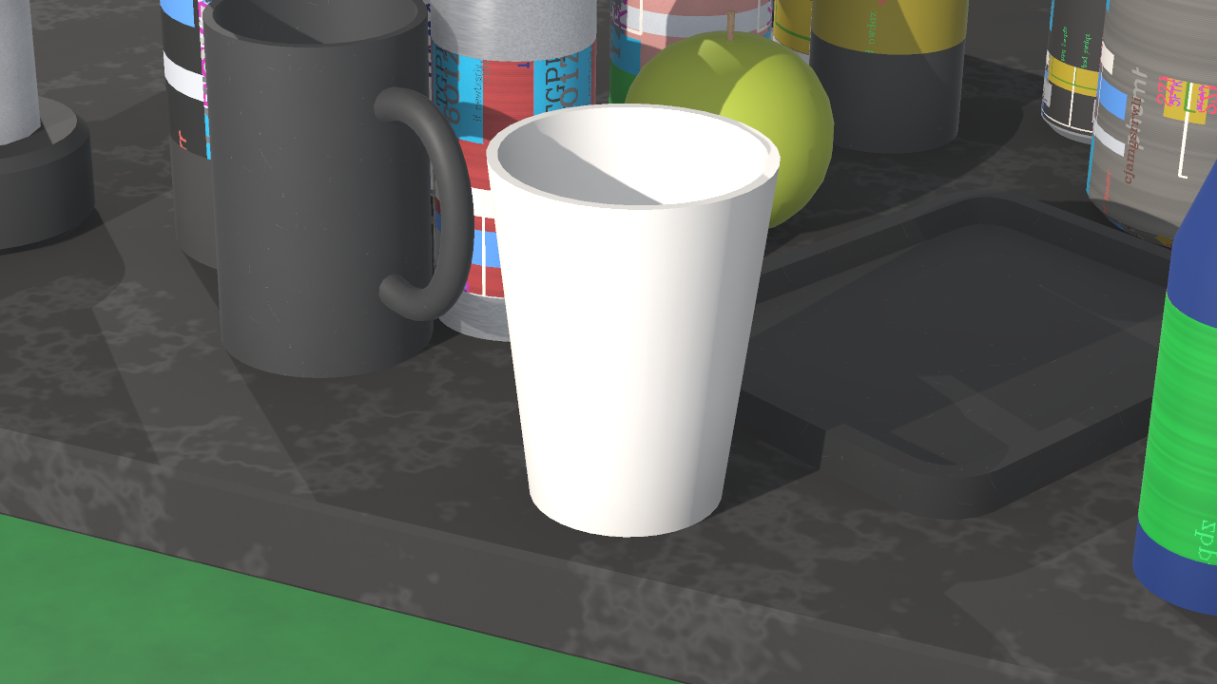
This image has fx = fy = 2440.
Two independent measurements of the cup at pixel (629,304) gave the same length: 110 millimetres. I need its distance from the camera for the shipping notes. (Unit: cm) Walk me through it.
Actual size ~ 11.0 cm (from the question)
Opposite edges: (626, 104), (681, 529)
Size in the image = sqrt((681 - 626)**2 + (529 - 104)**2) = 429 px
Distance from the camera = focal length * actual size / size in the image = 2440 * 11.0 / 429 = 62.6 cm
